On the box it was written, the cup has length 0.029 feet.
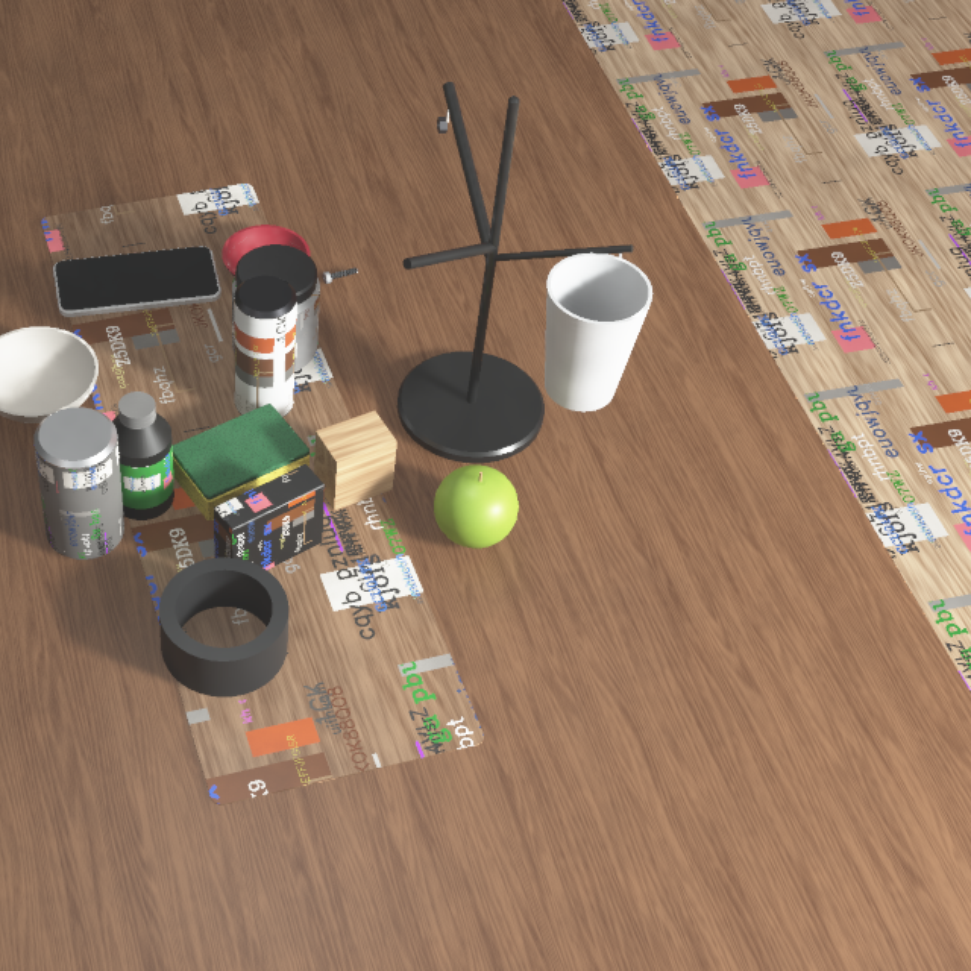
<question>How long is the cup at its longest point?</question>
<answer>I think there's been a mix-up: it looks like 0.4 feet, not 0.029 feet.</answer>
